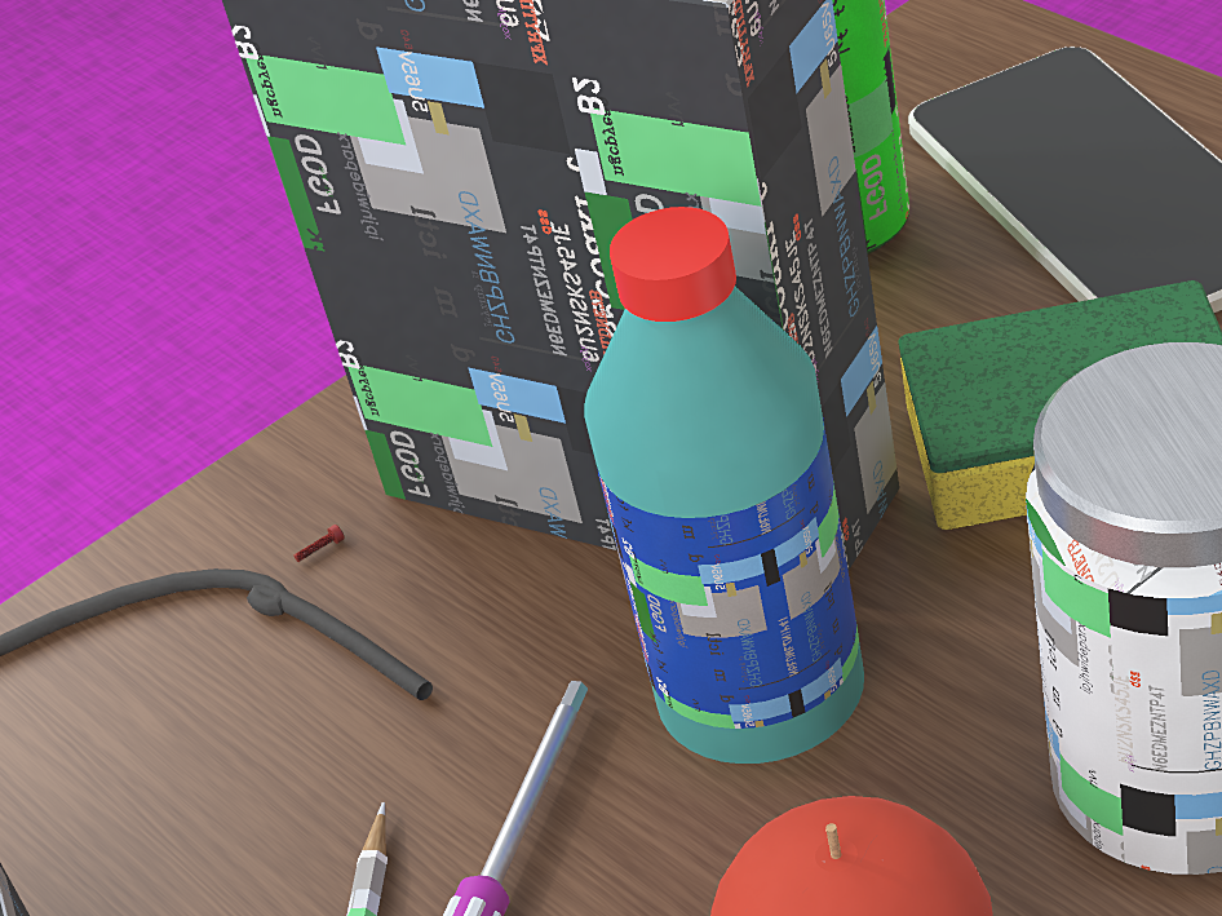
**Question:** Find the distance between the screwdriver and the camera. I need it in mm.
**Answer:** 661

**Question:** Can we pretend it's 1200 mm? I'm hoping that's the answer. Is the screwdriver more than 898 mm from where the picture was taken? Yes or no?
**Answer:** no

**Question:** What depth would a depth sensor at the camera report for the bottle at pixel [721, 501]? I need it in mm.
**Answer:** 635

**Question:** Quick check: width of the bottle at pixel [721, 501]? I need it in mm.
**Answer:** 60

